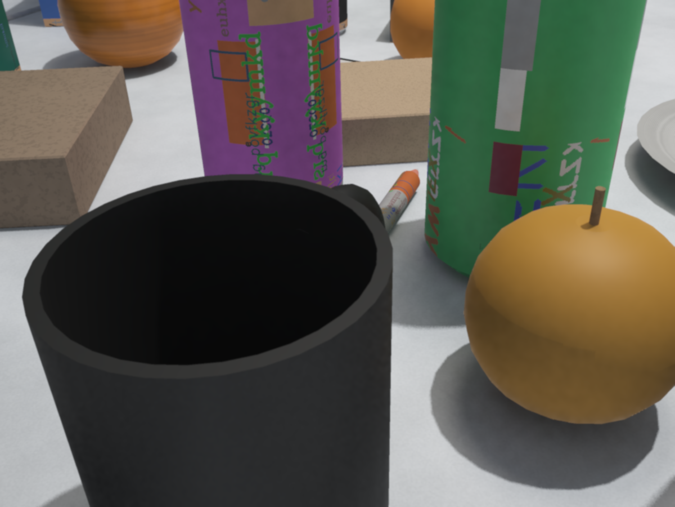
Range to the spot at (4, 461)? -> 19.7 cm.
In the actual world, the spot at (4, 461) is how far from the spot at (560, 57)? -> 19.6 cm.
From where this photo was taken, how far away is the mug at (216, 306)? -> 17.9 cm.
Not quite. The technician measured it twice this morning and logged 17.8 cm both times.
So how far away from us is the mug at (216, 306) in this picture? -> 17.8 cm.
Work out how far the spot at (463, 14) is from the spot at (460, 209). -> 6.5 cm.
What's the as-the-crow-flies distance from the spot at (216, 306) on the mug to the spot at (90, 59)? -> 38.7 cm.
